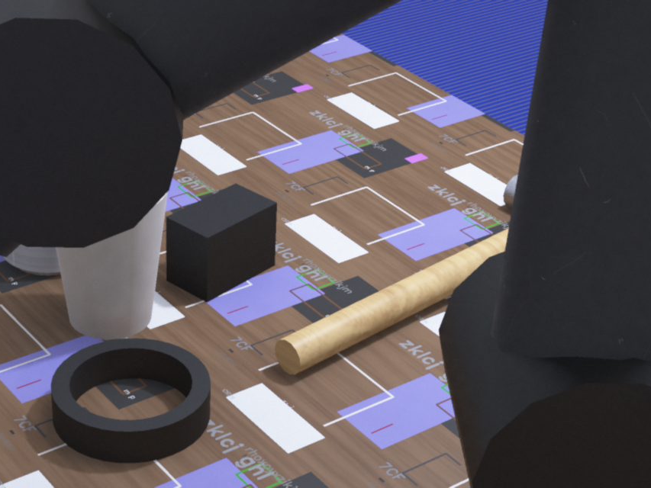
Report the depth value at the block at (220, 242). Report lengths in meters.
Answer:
approx. 1.064m
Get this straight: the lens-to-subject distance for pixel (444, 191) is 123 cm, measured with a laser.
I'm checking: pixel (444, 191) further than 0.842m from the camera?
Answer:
yes
